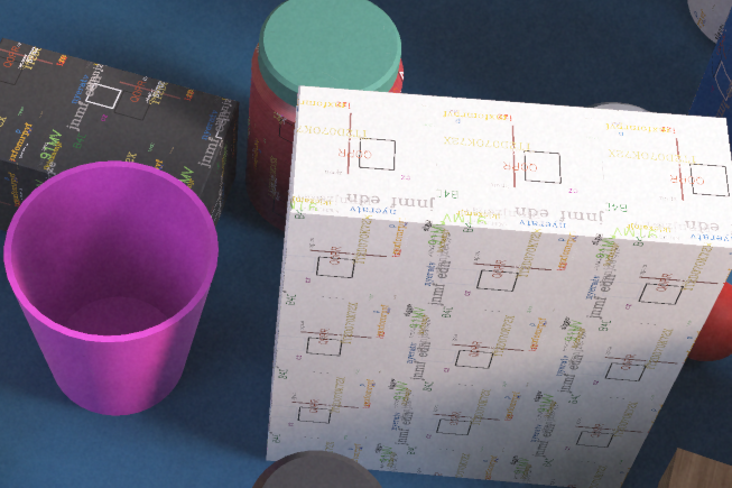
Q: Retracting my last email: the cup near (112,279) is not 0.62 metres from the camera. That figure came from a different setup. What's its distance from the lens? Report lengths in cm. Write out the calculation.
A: Physical span ≈ 8.8 cm
Opposite edges: (5, 251), (199, 314)
Span in the image = √((199 − 5)² + (314 − 251)²) = 204 px
Focal length ≈ 1640 px
Depth = focal length × physical span ÷ span in the image = 1640 × 8.8 ÷ 204 = 70.7 cm
